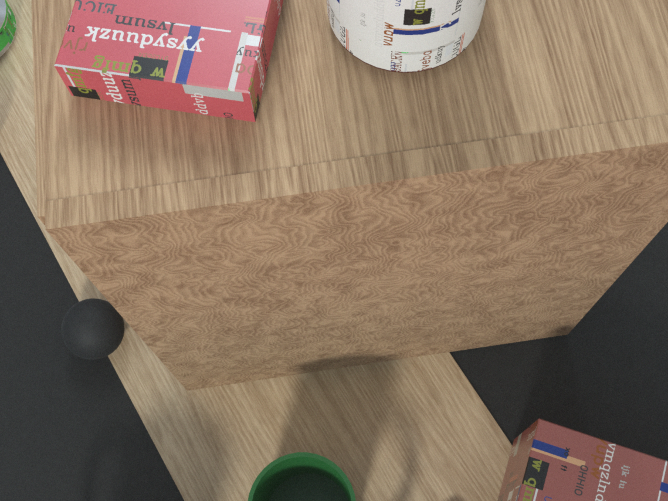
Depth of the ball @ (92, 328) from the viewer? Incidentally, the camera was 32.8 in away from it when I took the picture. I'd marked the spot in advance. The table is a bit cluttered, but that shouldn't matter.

32.8 in.

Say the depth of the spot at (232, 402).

Approximately 34 in.

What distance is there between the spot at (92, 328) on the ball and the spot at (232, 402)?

Approximately 6 in.

